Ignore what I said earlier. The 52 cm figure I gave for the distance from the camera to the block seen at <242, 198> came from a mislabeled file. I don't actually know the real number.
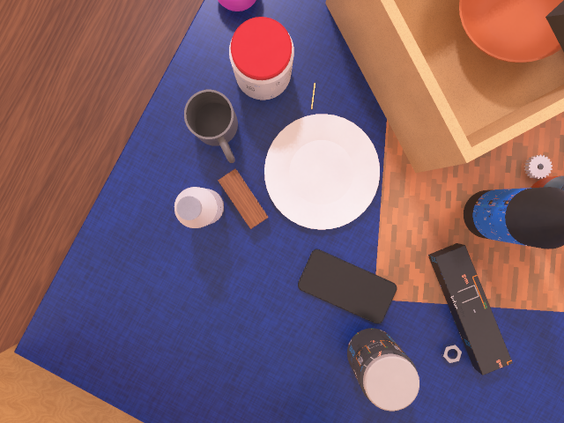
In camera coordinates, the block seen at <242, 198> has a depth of 80 cm.
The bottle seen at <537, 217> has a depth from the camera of 63 cm.
